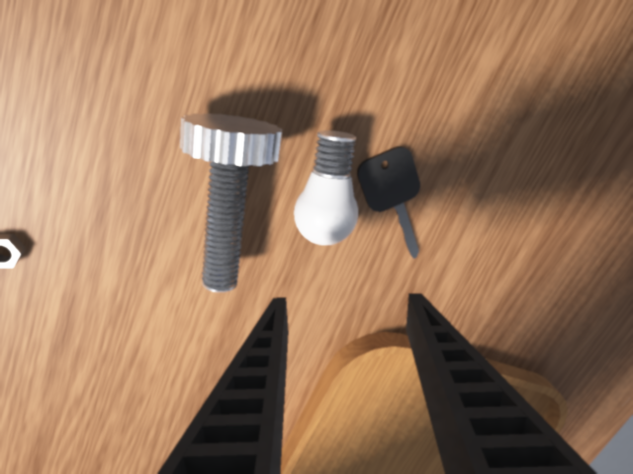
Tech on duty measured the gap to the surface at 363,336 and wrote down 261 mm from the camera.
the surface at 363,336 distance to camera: 261 mm
